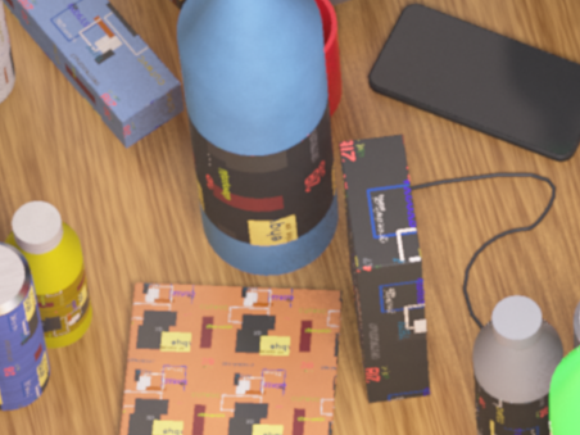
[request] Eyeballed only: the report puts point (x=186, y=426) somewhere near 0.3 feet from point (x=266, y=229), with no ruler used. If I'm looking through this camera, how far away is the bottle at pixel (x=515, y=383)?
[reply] Approx. 10.7 feet
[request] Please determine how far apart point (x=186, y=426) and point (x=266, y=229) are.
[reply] Approx. 0.4 feet
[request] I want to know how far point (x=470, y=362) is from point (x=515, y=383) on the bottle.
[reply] Approx. 0.4 feet
